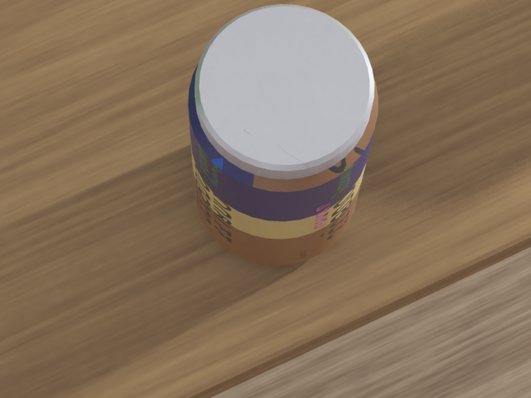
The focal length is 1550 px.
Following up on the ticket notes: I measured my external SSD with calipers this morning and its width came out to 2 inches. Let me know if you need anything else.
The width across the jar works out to 3.2 inches.
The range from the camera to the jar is 25.7 inches.
